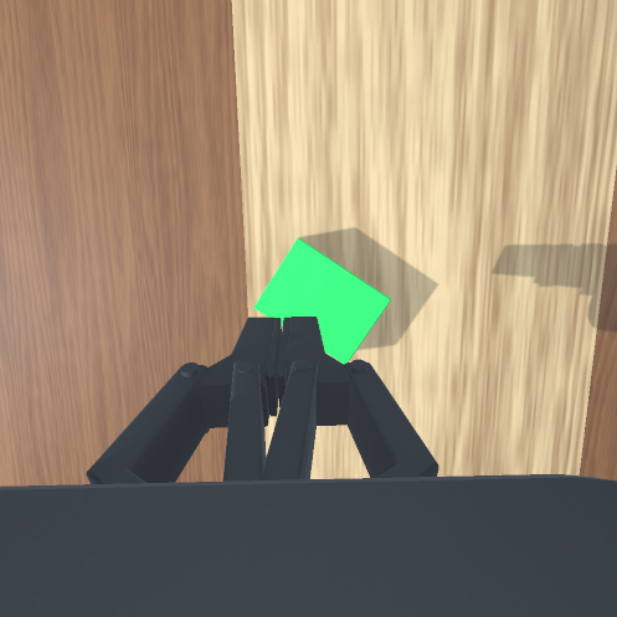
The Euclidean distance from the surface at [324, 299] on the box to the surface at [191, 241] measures 9 centimetres.
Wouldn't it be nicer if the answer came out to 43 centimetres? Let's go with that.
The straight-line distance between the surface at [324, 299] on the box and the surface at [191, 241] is 9 centimetres.
